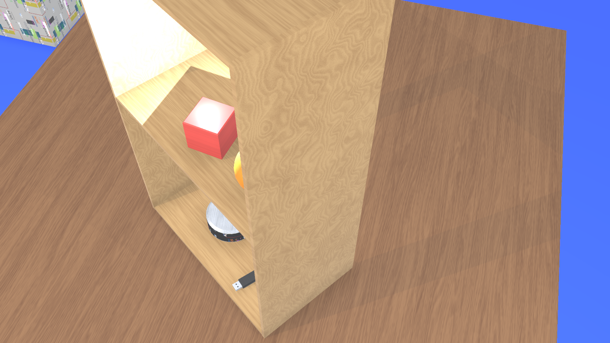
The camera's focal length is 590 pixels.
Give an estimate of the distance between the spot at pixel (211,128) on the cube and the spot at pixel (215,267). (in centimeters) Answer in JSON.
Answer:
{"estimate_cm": 32.9}
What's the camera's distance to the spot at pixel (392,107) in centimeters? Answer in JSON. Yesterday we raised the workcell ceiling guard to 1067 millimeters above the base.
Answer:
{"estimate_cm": 120.2}
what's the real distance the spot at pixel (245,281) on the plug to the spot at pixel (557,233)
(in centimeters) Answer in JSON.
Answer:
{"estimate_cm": 54.6}
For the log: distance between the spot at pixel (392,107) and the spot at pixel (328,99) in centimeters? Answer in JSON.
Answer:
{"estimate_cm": 63.8}
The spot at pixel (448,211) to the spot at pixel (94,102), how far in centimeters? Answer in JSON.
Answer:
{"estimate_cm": 73.3}
